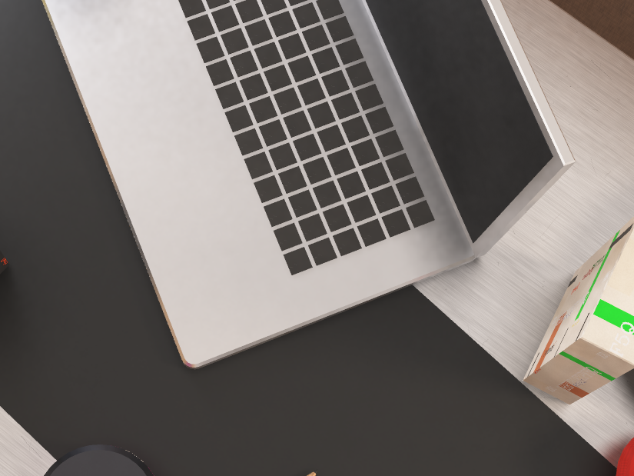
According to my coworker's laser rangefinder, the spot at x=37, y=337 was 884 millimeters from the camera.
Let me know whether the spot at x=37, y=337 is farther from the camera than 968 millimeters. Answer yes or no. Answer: No.
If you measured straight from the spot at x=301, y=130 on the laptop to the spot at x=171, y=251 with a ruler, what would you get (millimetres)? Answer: Roughly 113 millimeters.
